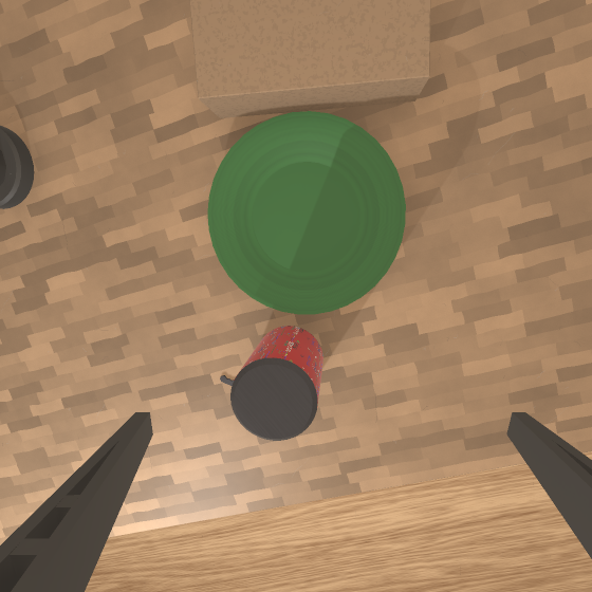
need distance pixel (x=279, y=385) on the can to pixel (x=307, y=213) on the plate approx. 7 in
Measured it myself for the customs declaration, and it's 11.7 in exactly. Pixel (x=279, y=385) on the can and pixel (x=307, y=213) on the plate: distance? 11.7 in
